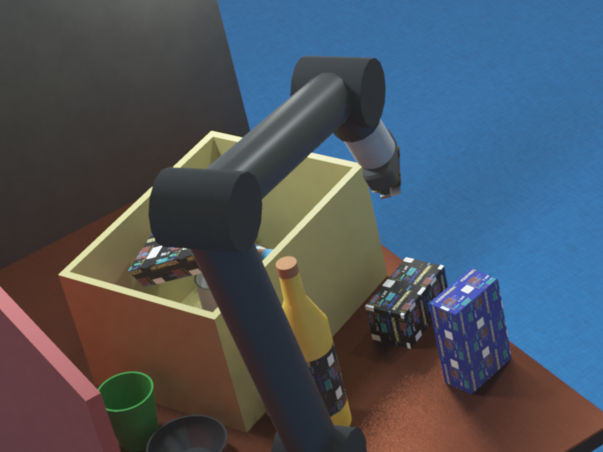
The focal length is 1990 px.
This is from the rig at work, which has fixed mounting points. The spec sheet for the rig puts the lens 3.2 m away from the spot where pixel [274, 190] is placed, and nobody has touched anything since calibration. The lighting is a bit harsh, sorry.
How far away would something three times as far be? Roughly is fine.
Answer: 9.6 m.
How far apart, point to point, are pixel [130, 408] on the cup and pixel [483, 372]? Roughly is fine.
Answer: 0.5 m.
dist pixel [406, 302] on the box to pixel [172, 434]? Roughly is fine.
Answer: 0.4 m.
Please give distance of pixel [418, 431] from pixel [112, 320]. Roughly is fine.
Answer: 0.5 m.
